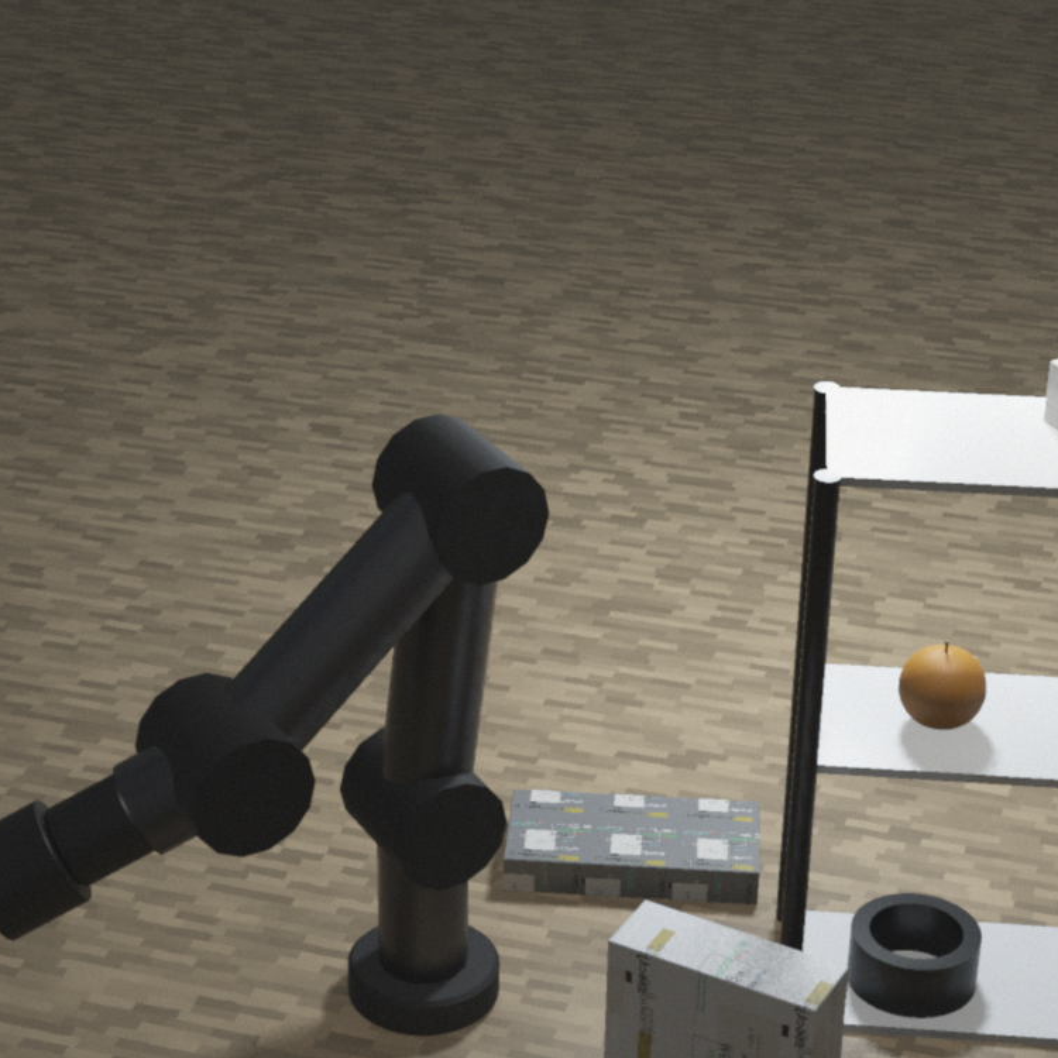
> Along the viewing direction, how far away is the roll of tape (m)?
2.15
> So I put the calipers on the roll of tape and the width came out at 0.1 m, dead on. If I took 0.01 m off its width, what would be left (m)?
0.09
